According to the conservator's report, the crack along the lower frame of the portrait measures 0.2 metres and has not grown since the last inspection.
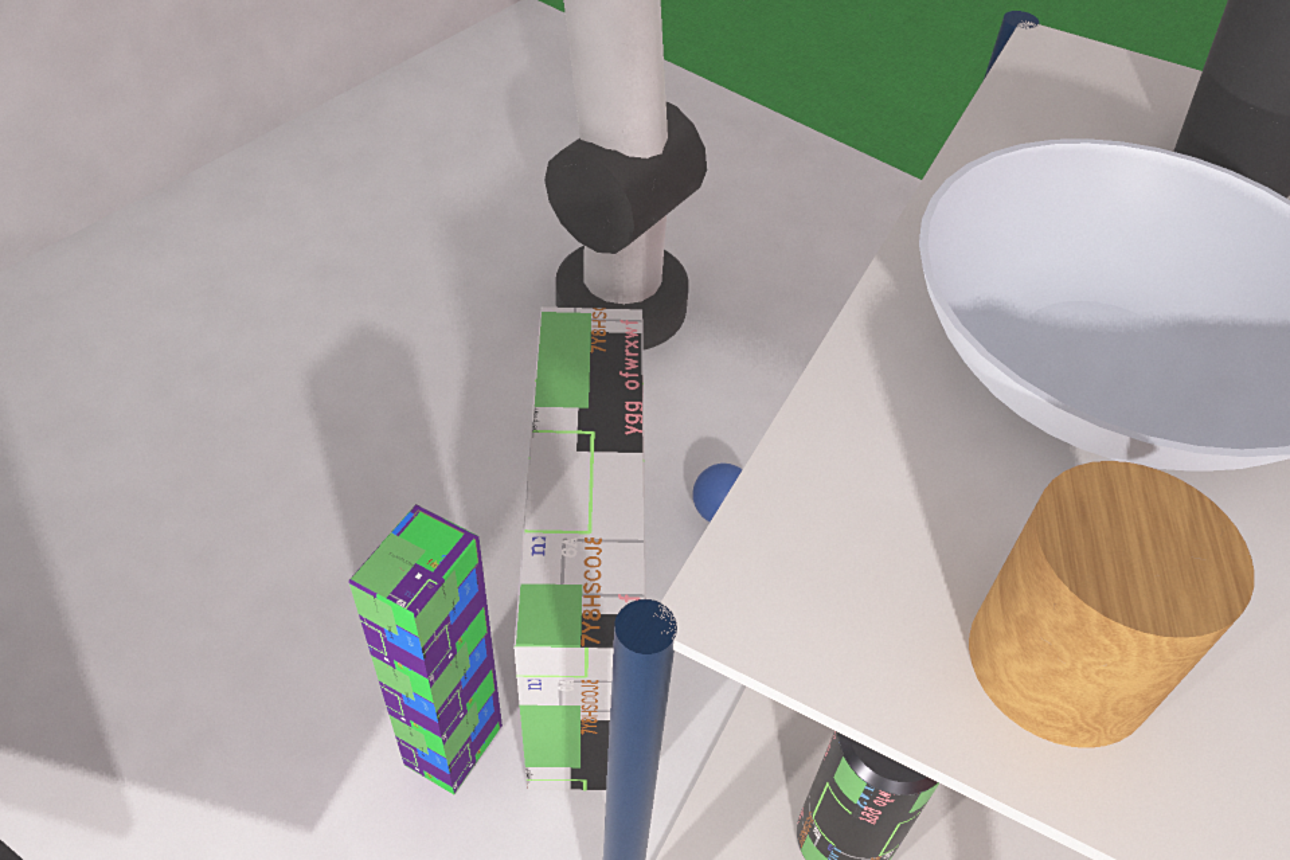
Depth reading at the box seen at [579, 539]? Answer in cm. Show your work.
Actual span ~ 5.9 cm
Endpoints: (523, 544), (643, 554)
Apparent span = sqrt((643 - 523)**2 + (554 - 544)**2) = 120 px
Focal length ~ 1070 px
Depth = focal length * actual span / apparent span = 1070 * 5.9 / 120 = 52.6 cm
